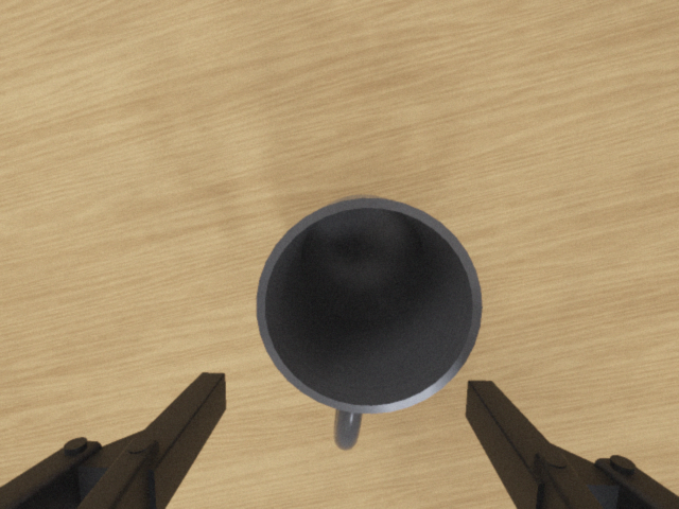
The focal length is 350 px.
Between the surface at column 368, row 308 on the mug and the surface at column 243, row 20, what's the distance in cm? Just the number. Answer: 16.2
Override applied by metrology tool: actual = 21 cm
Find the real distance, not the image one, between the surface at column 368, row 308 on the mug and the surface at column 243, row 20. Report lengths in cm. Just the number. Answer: 21
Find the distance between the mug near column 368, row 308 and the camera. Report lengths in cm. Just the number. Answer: 25.6
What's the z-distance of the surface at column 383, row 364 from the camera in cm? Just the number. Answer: 19.1
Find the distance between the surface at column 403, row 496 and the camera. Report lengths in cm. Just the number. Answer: 28.9
